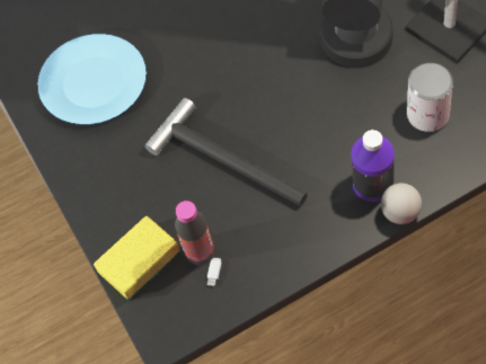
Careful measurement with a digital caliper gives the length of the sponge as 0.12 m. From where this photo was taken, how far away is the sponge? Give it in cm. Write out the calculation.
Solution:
Physical size ≈ 12.0 cm (from the question)
Edge pixels: (110, 283), (164, 232)
Size in the image = √((164 − 110)² + (283 − 232)²) = 74 px
Focal length ≈ 1100 px
Distance = focal length × physical size / size in the image = 1100 × 12.0 / 74 = 178.4 cm
